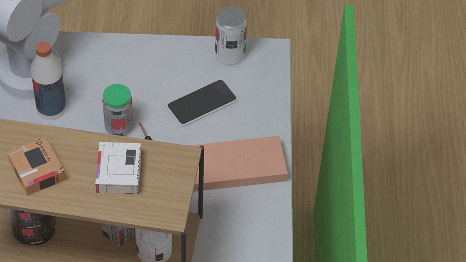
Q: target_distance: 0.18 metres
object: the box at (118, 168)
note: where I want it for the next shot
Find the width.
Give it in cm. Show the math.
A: Distance ≈ 222.8 cm
Edges: (97, 167), (139, 168)
Apparent span = √((139 - 97)² + (168 - 167)²) = 42 px
Focal length ≈ 1250 px
Real span = distance · apparent span / focal length = 222.8 · 42 / 1250 = 7.5 cm
